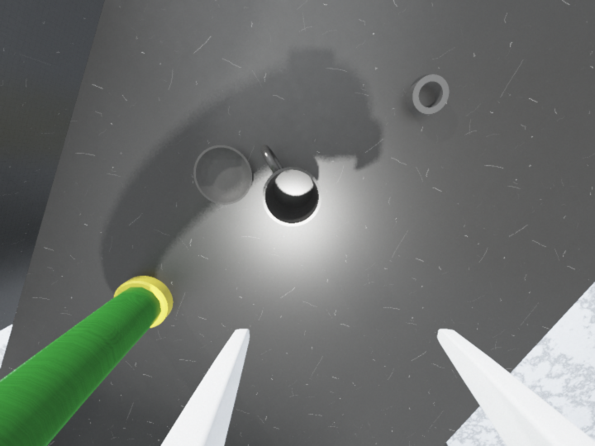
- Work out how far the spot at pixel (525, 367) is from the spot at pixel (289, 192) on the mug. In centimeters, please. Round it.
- 201 centimeters
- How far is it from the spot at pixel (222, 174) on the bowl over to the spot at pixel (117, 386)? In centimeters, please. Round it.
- 47 centimeters
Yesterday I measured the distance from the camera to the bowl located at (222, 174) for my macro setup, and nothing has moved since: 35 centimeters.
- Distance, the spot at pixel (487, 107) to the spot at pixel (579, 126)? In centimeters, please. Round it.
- 14 centimeters
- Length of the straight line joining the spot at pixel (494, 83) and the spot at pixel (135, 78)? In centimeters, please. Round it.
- 50 centimeters
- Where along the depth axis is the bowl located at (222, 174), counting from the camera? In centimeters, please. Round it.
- 35 centimeters
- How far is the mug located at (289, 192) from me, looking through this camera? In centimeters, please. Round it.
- 36 centimeters
